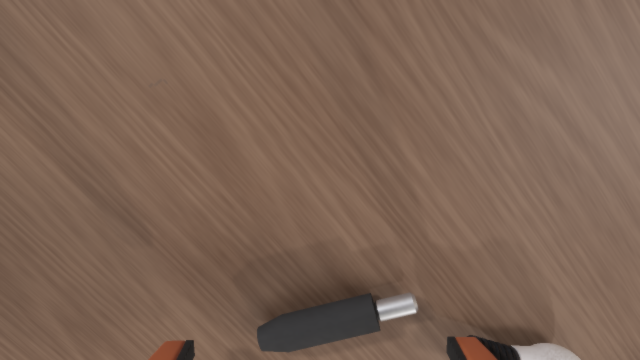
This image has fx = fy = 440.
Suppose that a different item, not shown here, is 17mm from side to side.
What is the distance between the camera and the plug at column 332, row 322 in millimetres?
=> Around 112mm
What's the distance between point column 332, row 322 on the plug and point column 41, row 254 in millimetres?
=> Around 80mm
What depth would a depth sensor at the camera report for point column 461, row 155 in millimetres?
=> Around 107mm
